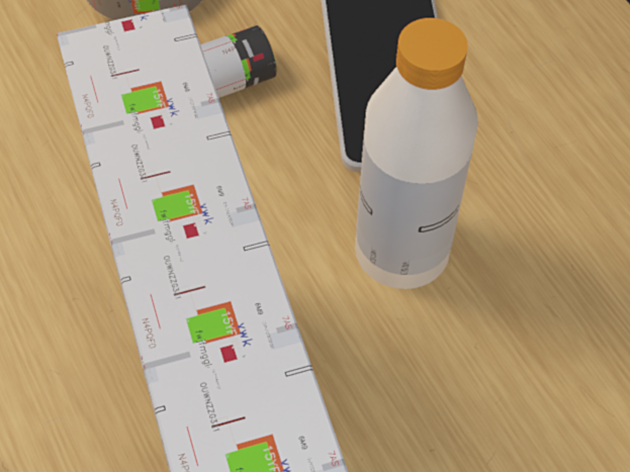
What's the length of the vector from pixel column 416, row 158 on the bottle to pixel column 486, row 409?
~5.7 inches
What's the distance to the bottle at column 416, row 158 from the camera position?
~20.8 inches
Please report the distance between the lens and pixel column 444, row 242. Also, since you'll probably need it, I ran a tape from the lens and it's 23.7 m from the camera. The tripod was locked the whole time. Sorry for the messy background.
About 23.7 inches, going by the photo. Is 23.7 m a typo?
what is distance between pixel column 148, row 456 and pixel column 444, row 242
~7.4 inches
